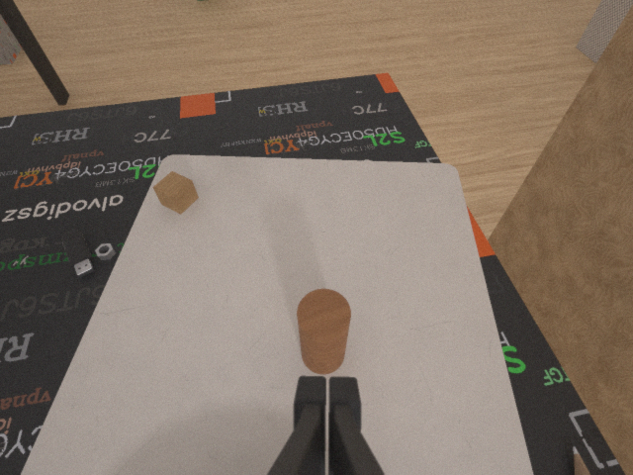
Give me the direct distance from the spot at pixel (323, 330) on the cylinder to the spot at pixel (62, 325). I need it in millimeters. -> 214
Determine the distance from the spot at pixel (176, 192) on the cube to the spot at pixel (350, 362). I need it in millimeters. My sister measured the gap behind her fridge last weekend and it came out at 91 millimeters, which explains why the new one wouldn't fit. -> 211
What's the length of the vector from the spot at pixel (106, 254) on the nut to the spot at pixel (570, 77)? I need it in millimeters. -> 2190
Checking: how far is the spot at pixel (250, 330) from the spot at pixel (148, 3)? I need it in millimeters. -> 2764
